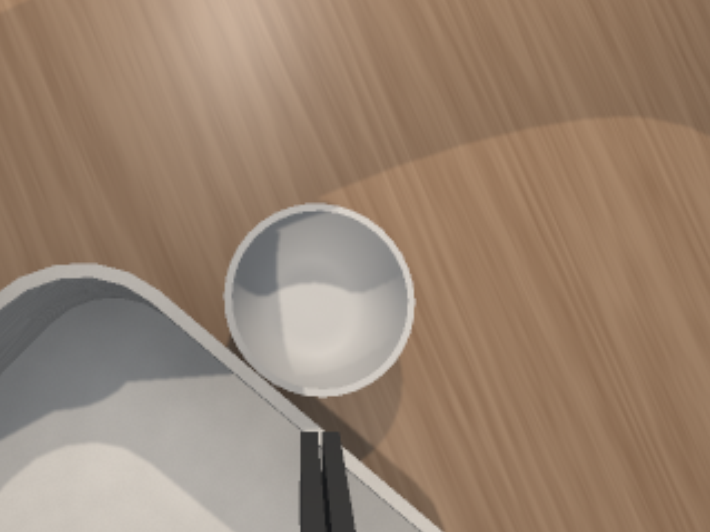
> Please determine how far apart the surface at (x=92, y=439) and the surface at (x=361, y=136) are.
185 mm
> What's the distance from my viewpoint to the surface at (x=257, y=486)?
179 mm
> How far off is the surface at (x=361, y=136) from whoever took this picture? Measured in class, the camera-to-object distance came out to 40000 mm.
About 234 mm, going by the photo. Is 40000 mm a typo?
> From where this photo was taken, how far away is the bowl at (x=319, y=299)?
205 mm
